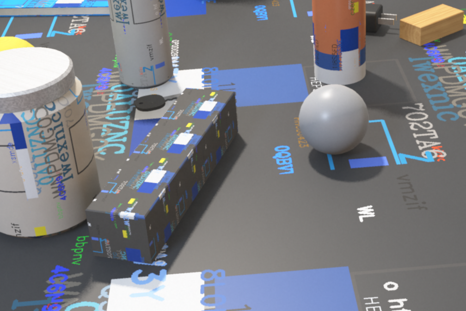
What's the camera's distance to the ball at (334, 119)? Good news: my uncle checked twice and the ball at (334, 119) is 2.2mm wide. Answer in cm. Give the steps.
2.2mm can't be right, so I'll go by the picture.
Actual span ~ 5.5 cm
Edges: (302, 134), (364, 103)
Span in pixels = sqrt((364 - 302)**2 + (134 - 103)**2) = 69 px
Focal length ~ 880 px
Distance = focal length * actual span / span in pixels = 880 * 5.5 / 69 = 70.1 cm
